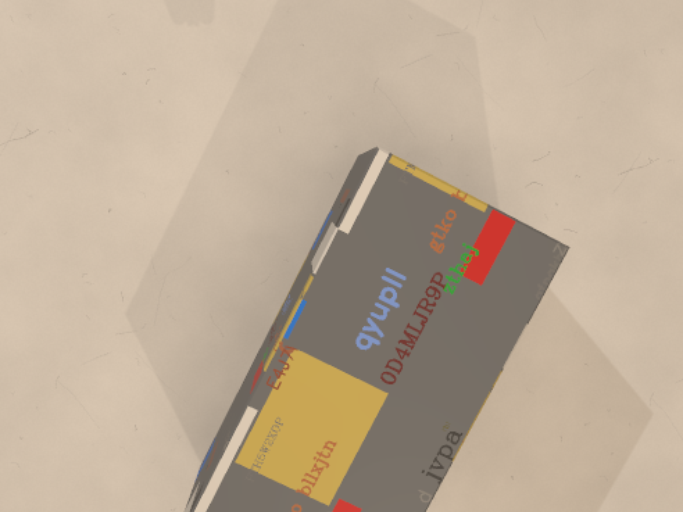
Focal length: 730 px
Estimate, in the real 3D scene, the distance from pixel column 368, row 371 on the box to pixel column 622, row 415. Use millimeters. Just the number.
154
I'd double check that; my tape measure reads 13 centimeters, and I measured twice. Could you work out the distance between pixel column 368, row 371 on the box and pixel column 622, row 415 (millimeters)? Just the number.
130
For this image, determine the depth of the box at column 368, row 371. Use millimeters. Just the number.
200
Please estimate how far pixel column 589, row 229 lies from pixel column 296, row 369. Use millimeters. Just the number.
132
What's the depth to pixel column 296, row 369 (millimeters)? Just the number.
199
